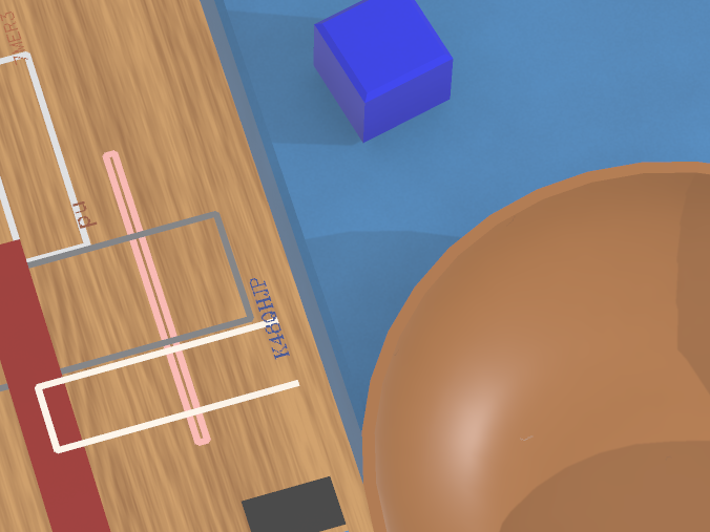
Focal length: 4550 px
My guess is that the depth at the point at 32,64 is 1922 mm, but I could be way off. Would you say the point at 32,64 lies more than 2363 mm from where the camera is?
no

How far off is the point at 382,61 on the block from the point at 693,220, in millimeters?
approx. 87 mm

